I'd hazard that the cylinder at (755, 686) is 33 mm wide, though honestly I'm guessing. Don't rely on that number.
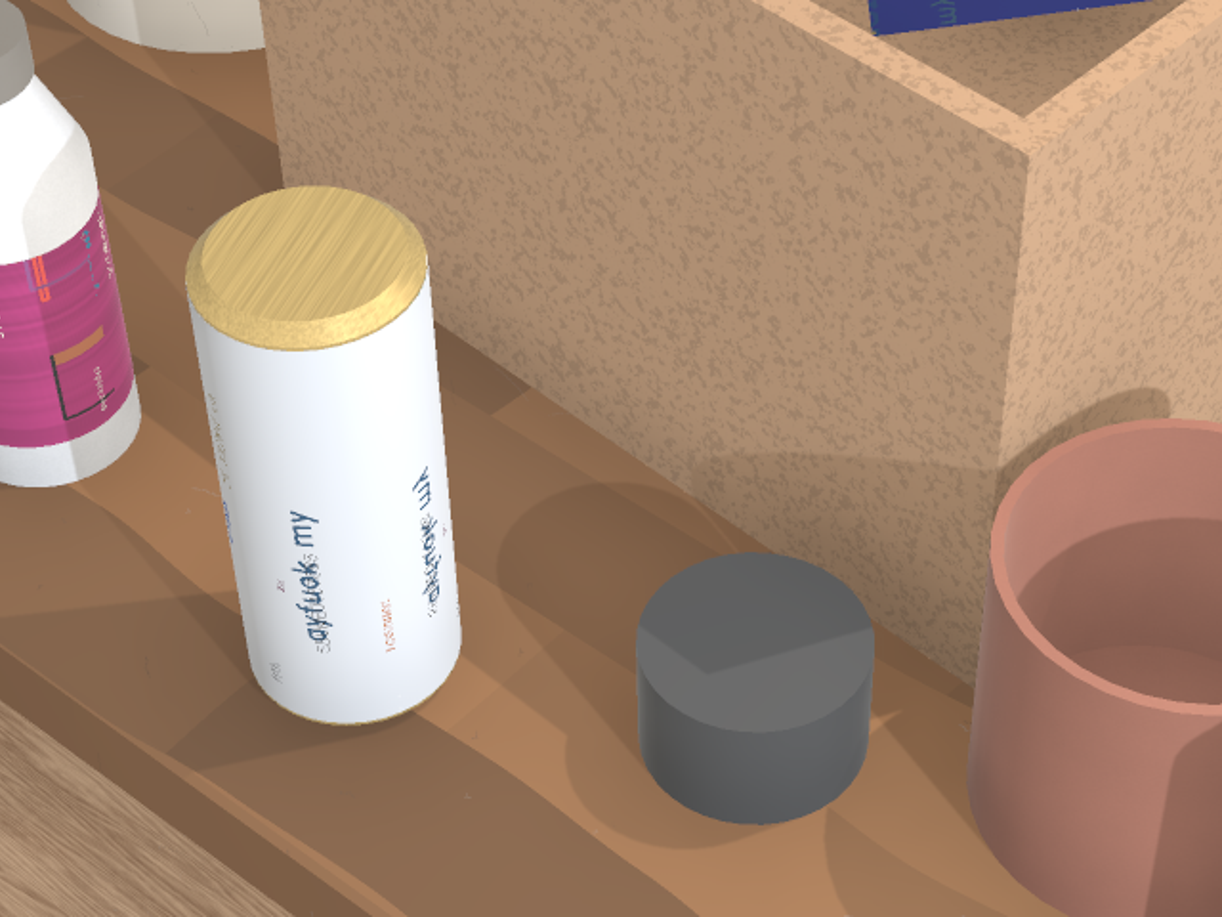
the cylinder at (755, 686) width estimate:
55 mm.
